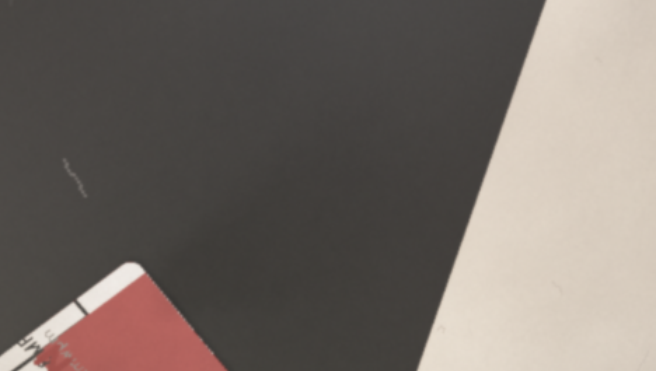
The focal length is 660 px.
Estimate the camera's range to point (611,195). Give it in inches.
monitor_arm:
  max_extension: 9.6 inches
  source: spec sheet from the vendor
7.2
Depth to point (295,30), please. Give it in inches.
6.3
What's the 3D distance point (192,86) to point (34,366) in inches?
3.3
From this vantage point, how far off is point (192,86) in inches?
6.2
